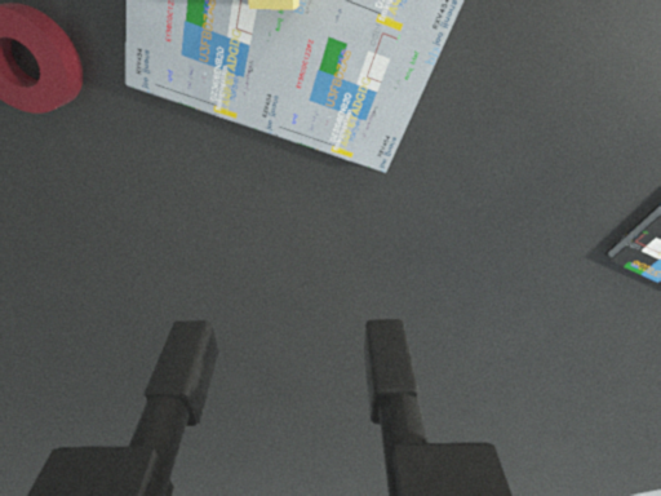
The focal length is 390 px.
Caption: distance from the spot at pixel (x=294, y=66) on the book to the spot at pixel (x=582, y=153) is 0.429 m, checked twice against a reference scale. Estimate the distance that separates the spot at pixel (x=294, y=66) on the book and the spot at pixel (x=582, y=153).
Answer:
0.429 m
